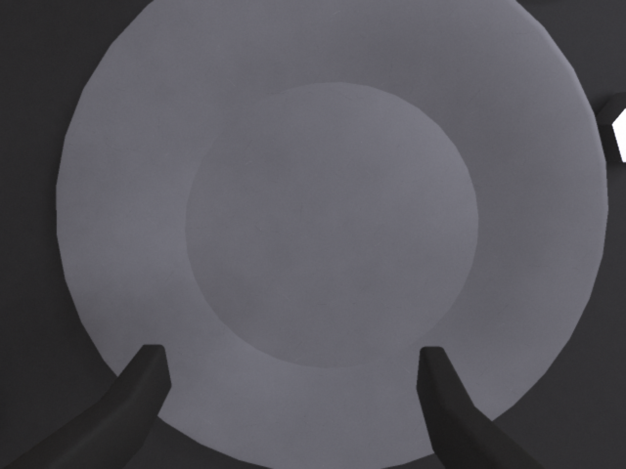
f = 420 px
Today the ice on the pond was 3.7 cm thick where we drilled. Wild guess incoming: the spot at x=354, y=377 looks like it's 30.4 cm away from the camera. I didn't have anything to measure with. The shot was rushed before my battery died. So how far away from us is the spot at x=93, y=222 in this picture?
20 cm
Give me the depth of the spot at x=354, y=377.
23.4 cm
